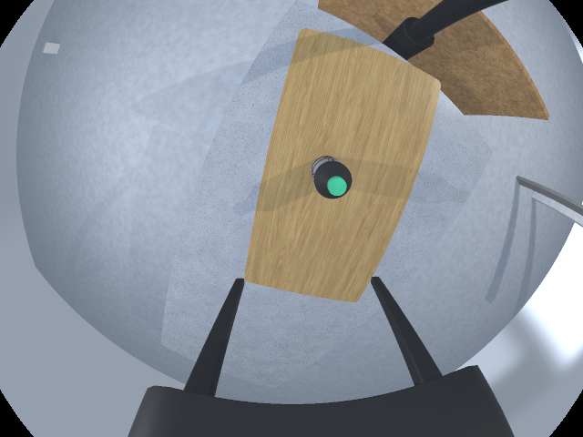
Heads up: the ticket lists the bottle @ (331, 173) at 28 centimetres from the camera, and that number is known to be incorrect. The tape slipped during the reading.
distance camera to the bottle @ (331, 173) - 34 centimetres
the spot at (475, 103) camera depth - 45 centimetres
